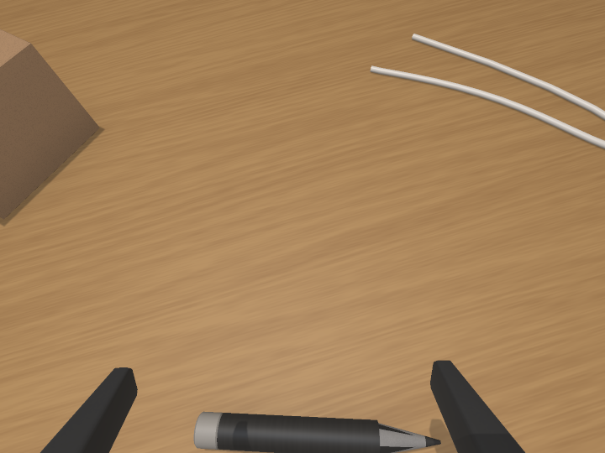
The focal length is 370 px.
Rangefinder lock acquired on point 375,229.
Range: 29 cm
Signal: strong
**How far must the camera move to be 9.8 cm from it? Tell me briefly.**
Going by the figure you gave, it's 19.2 cm.

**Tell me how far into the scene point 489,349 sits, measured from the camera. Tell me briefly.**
The depth is 24.4 cm.

